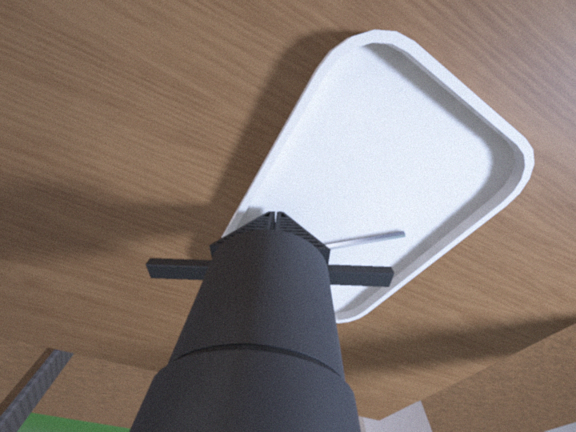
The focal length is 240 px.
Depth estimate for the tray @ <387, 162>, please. 6 inches
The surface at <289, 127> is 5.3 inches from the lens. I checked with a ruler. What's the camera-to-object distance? 5.3 inches
